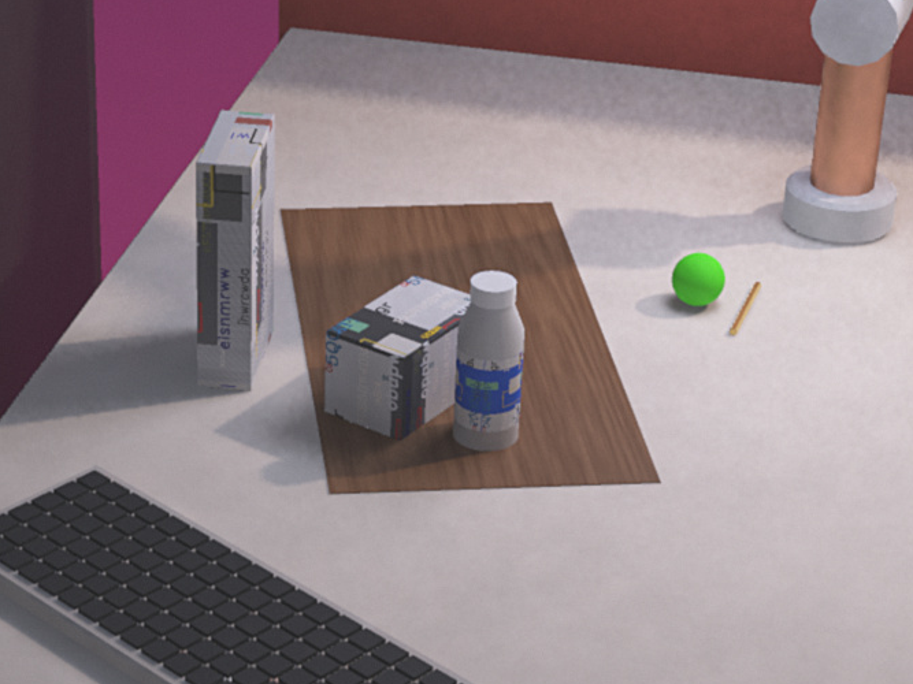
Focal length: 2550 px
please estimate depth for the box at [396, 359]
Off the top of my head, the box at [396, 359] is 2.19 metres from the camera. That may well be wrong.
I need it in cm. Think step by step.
Physical size ~ 9.0 cm
Opposite edges: (327, 345), (455, 366)
Size in the image = sqrt((455 - 327)**2 + (366 - 345)**2) = 130 px
Depth = focal length * physical size / size in the image = 2550 * 9.0 / 130 = 176.5 cm
